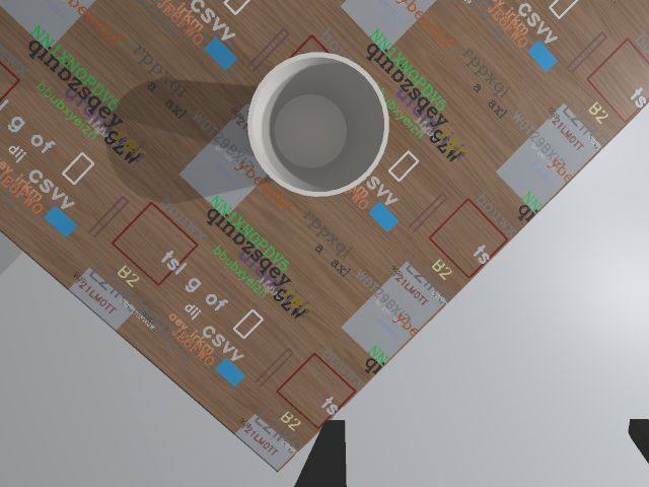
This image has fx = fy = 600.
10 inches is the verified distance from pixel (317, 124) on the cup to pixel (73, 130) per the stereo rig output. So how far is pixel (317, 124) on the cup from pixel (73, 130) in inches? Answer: 10
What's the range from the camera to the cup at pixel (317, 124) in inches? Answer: 25
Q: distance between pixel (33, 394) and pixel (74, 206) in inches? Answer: 48.2
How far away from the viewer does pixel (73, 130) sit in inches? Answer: 24.5
